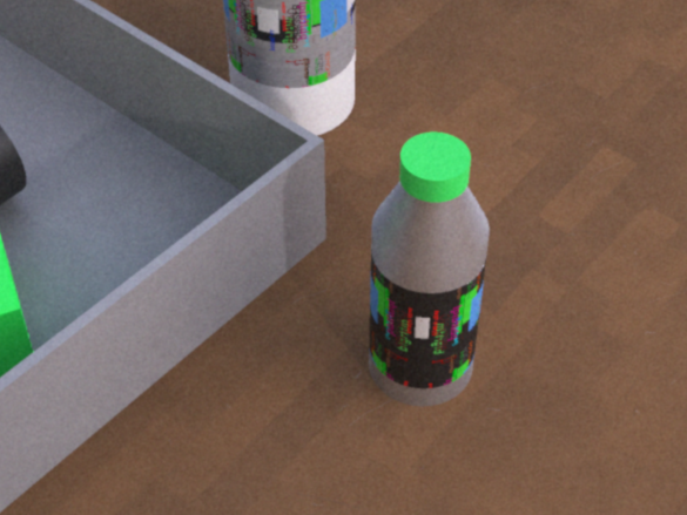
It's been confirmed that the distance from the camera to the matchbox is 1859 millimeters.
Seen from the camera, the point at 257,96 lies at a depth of 738 millimeters.
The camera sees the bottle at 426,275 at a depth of 553 millimeters.
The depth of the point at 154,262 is 591 millimeters.
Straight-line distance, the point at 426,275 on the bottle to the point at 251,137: 171 millimeters.
